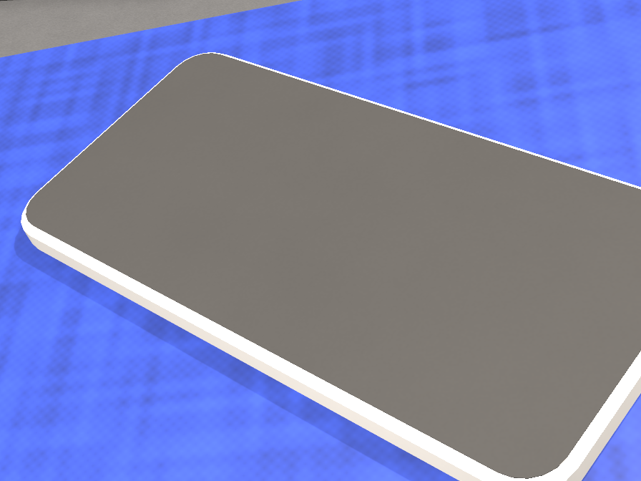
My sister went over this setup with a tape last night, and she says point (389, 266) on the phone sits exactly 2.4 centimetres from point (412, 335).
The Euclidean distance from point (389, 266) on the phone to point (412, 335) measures 2.4 centimetres.
